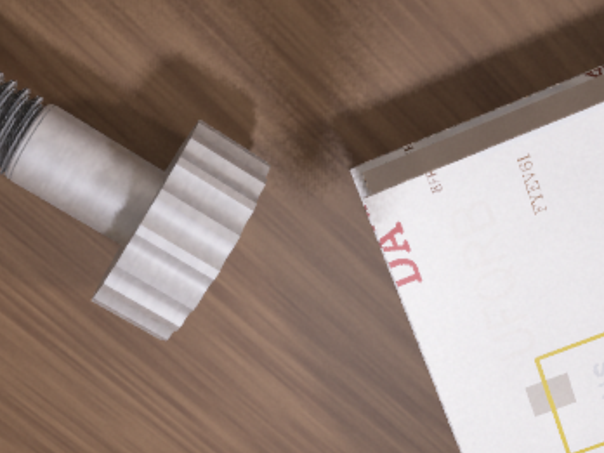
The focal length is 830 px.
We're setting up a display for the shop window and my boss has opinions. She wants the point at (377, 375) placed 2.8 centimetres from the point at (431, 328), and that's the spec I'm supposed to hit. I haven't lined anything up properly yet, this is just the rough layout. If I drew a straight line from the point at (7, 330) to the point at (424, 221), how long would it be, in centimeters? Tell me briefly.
As the crow flies, the point at (7, 330) to the point at (424, 221) is 9.3 cm.
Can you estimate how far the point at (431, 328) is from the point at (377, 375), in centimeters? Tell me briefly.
Measured in 3D, the distance from the point at (377, 375) to the point at (431, 328) is 3.3 cm.
